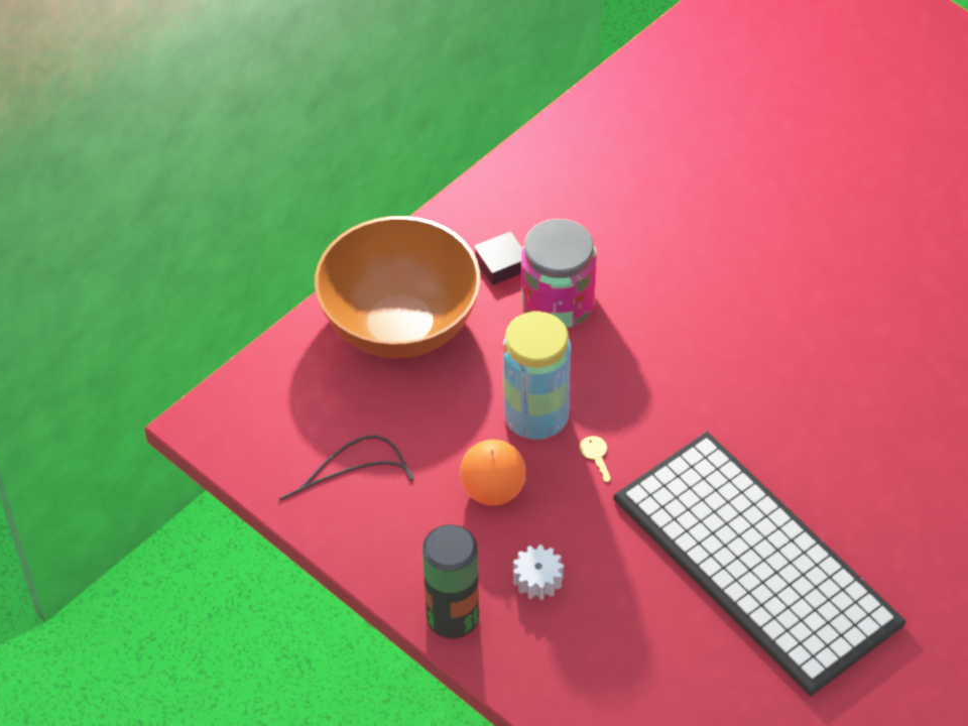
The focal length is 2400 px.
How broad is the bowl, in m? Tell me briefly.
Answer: Somewhere near 0.18 meters.
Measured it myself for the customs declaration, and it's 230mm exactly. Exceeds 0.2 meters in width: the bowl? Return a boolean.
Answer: true
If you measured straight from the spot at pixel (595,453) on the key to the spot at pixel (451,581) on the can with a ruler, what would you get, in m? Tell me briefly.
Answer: It comes to 0.38 meters.
